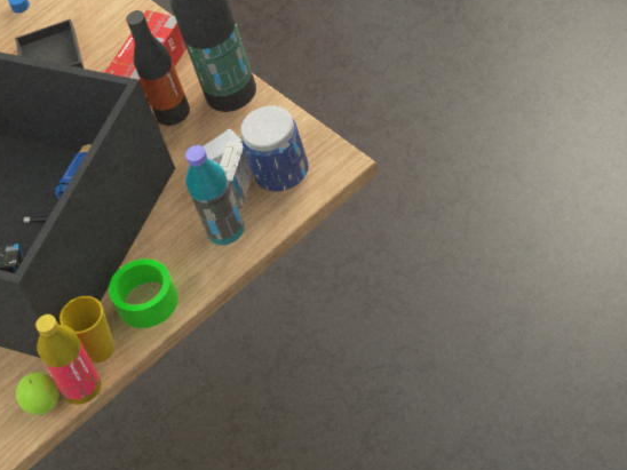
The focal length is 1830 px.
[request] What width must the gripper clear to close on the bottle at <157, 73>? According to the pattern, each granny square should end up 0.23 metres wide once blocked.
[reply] Something like 0.06 metres.
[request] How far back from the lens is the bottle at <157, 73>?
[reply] Approximately 2.96 metres.
